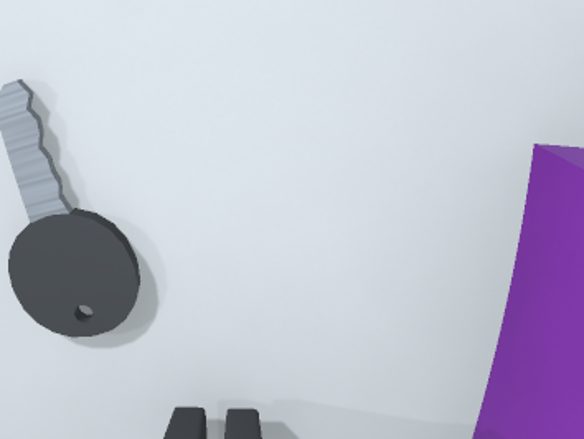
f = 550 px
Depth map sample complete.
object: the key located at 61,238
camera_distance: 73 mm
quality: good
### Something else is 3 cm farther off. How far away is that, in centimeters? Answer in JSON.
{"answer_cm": 10.3}

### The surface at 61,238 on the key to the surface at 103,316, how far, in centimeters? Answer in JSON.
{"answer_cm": 1.4}

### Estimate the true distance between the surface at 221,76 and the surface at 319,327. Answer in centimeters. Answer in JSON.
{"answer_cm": 4.1}

